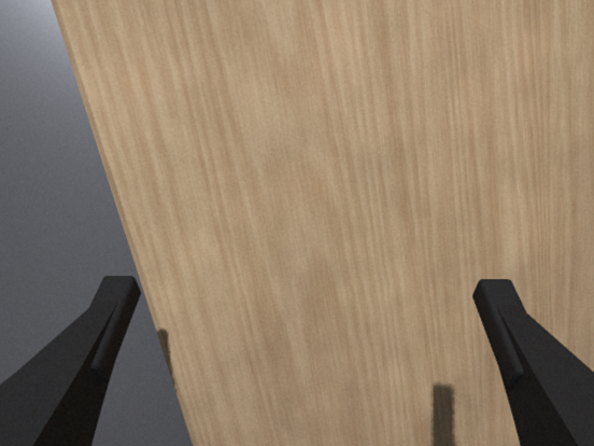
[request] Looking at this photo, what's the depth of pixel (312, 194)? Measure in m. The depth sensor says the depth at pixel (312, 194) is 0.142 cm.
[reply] About 0.142m, going by the photo. Is 0.142 cm a typo?
